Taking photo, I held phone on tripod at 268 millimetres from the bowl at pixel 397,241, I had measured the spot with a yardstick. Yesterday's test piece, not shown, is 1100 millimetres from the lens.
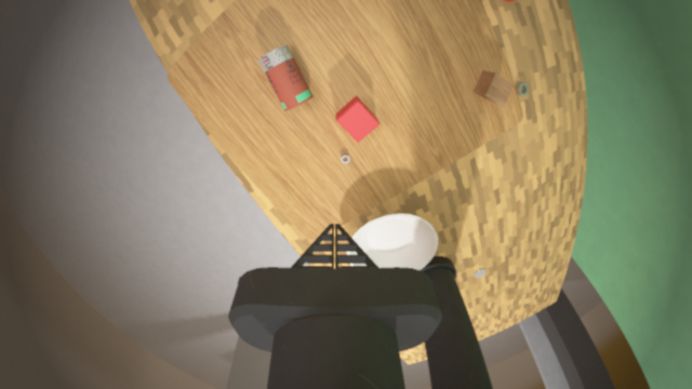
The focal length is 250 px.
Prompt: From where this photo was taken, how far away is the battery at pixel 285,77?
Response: The depth is 159 millimetres.

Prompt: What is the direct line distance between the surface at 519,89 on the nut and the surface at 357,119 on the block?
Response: It comes to 156 millimetres.

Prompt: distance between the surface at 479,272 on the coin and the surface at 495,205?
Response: Straight line: 116 millimetres.

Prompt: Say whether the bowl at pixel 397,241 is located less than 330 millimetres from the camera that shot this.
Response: yep

